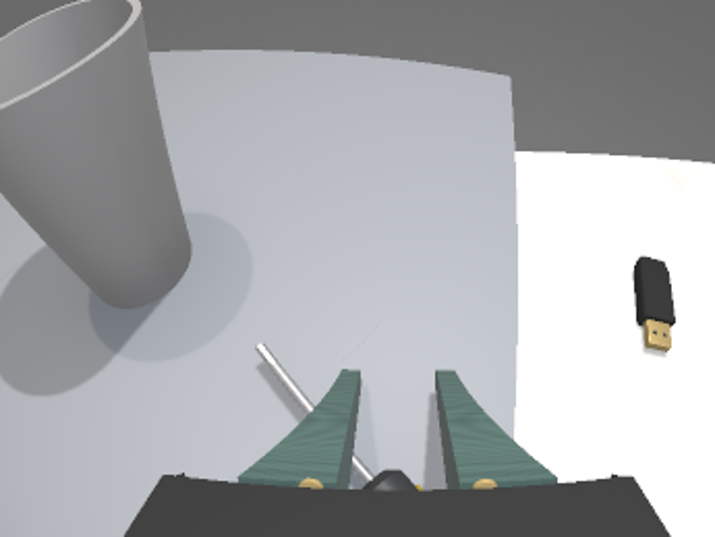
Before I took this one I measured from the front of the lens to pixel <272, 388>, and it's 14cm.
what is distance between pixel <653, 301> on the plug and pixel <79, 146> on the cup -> 18.5cm.
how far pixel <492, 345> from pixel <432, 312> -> 2.3cm.
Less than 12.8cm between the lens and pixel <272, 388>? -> No.
